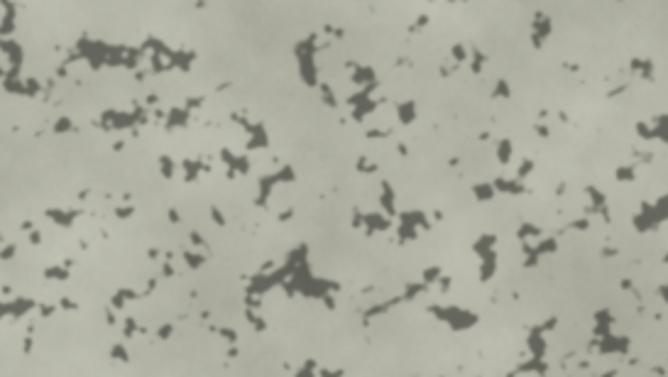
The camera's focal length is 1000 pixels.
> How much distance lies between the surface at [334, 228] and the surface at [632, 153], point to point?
0.11 m
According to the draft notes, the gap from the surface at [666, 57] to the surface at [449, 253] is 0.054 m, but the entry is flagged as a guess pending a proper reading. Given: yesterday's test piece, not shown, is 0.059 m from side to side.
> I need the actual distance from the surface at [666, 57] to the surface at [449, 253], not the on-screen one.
0.103 m
